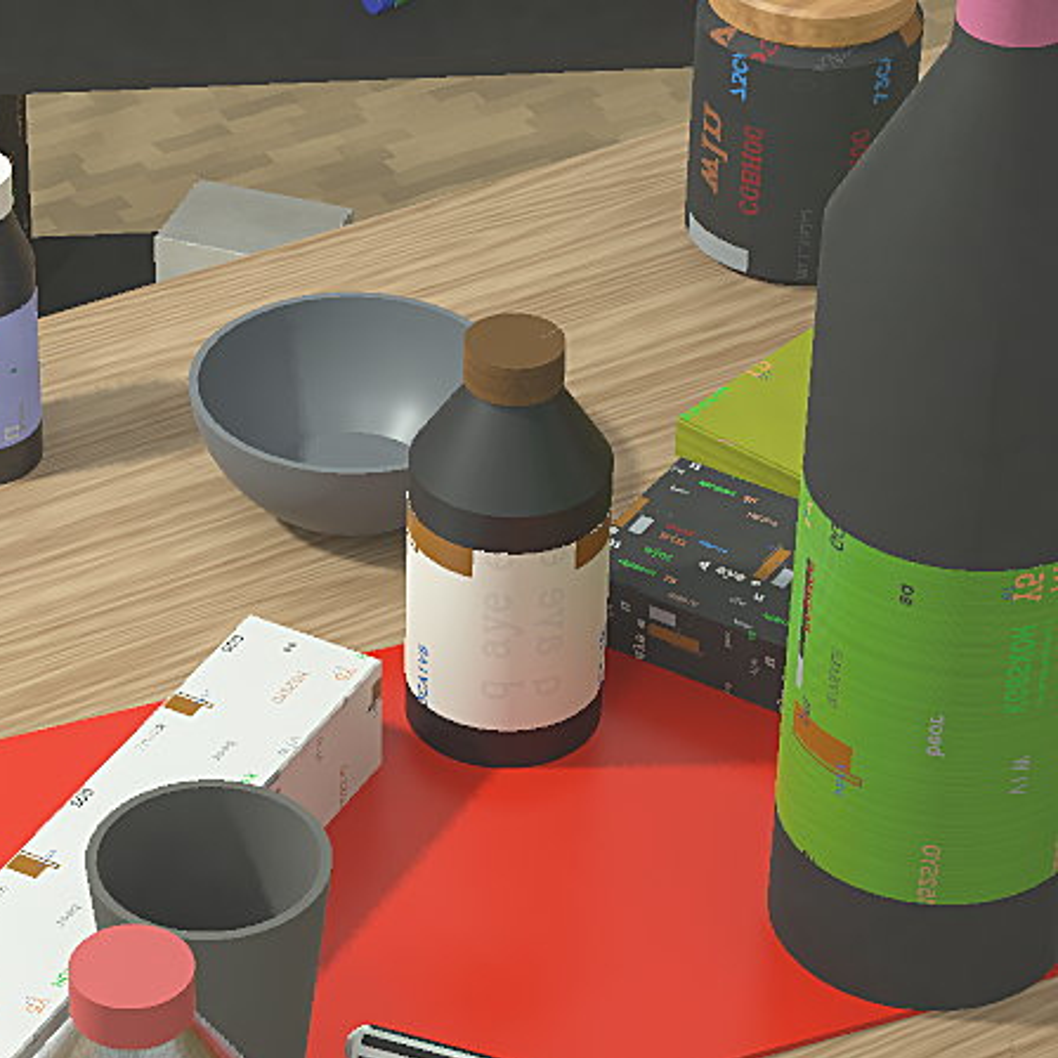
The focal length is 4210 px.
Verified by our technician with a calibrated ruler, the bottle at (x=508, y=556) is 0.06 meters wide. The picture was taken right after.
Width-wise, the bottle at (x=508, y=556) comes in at 0.06 meters.
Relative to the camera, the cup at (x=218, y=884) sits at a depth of 1.152 meters.
